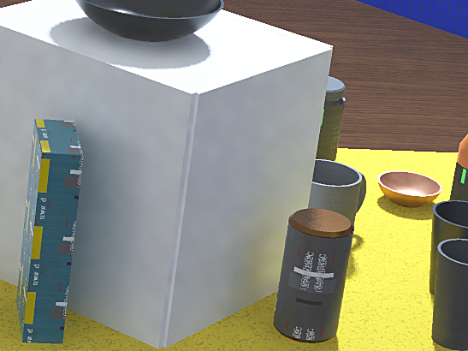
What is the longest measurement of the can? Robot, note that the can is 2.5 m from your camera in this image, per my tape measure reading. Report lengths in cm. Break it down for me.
Distance from the camera ≈ 250.0 cm (your figure)
Edges: (301, 342), (323, 209)
Span in the image = √((323 - 301)² + (342 - 209)²) = 135 px
Focal length ≈ 1880 px
Actual span = distance from the camera · span in the image / focal length = 250.0 · 135 / 1880 = 18.0 cm
